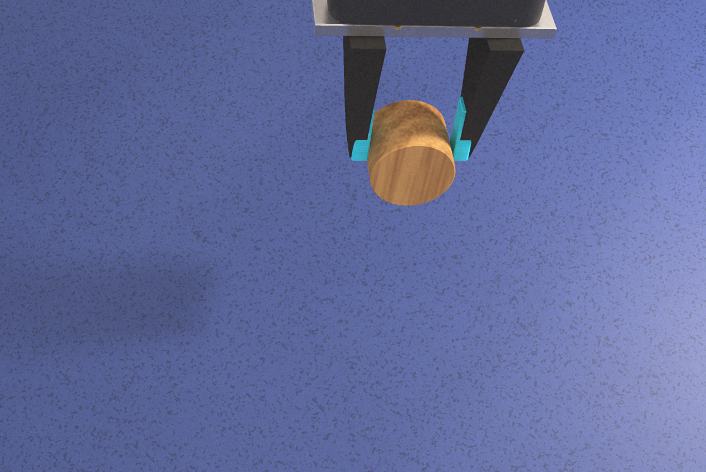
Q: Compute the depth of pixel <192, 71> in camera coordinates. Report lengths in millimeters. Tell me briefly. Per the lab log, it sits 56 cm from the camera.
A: 560 mm from the camera.
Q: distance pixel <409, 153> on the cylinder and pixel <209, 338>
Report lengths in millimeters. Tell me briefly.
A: 137 mm
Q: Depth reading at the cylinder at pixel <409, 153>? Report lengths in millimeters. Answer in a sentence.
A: That's 413 mm.
